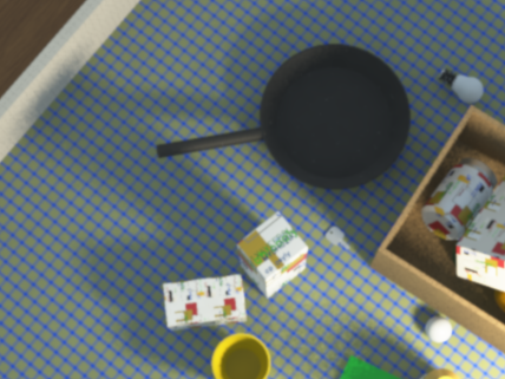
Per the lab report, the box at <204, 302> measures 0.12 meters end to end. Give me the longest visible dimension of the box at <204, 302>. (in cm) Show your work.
Actual span = 12.0 cm (given)
No estimate is needed, so the answer is 12.0 cm.
